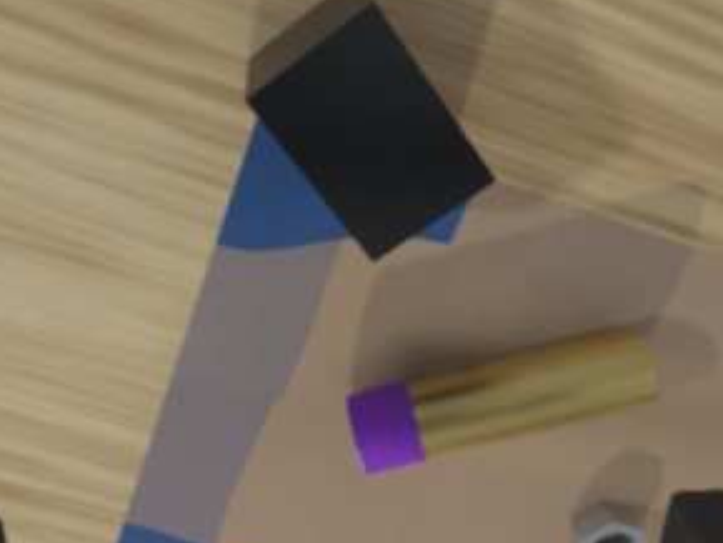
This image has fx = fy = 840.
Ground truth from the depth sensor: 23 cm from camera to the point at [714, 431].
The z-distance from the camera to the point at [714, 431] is 23 cm.
